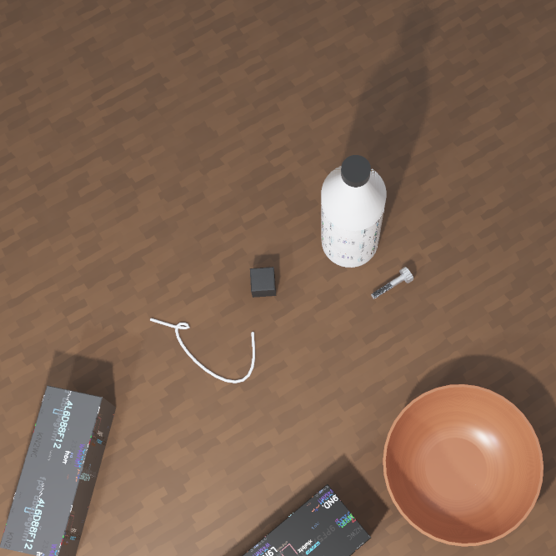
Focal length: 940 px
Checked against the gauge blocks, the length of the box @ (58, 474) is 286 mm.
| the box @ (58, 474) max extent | 286 mm |
